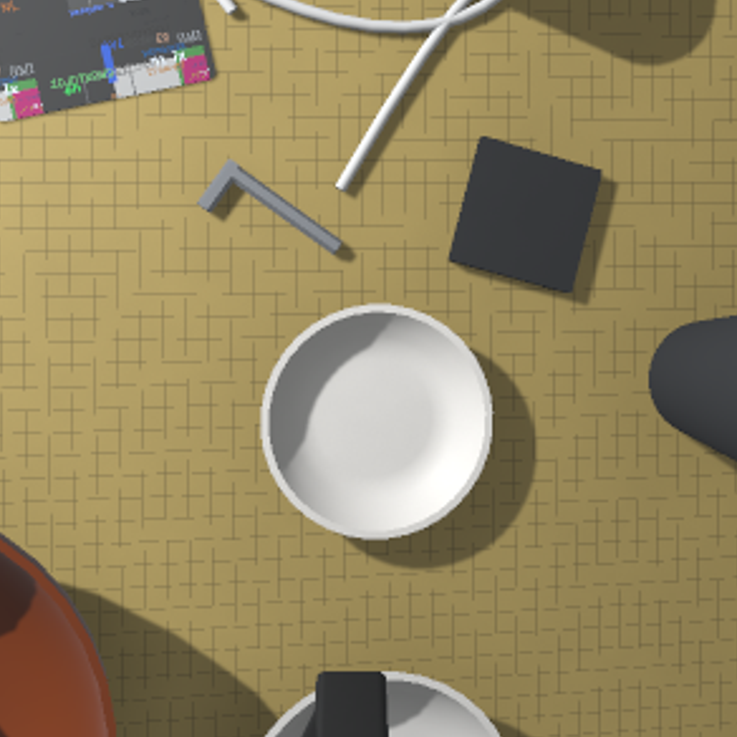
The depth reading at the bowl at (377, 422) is 376 mm.
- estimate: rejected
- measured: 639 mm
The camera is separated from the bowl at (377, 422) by 639 mm.
